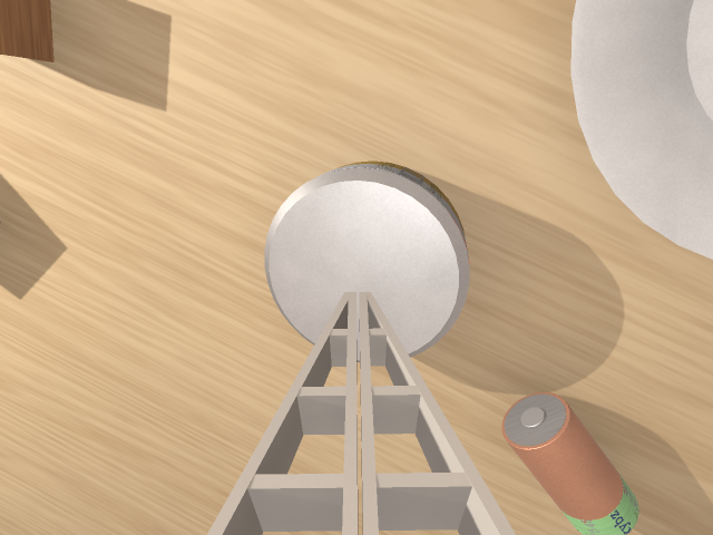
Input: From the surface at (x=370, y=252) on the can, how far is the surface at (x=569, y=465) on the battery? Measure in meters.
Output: 0.127
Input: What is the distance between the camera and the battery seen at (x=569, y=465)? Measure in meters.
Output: 0.16
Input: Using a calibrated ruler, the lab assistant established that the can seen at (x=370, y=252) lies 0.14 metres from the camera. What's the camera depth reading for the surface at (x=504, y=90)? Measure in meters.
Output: 0.141
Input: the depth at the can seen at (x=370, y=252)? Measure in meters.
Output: 0.14
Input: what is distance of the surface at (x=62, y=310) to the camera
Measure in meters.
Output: 0.238
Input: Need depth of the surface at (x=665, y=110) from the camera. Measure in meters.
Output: 0.125
